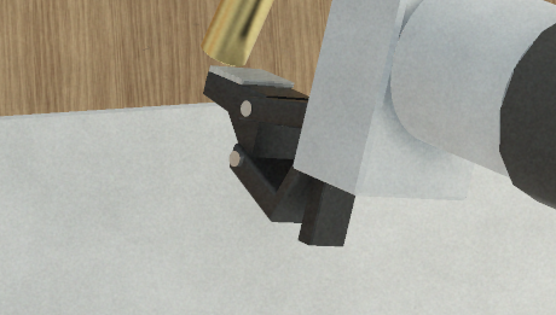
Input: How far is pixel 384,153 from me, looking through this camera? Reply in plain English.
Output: Pixel 384,153 sits about 113.2 cm away.
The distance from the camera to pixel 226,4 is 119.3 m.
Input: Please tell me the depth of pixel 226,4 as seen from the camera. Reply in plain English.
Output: 119.3 m can't be right. It looks like about 119.3 cm.
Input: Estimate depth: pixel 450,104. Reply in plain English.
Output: Approximately 110.4 cm.
